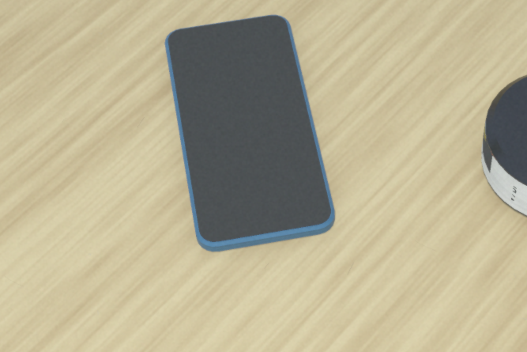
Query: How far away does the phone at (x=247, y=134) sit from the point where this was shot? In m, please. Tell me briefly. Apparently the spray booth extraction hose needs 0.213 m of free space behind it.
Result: That's 0.767 m.
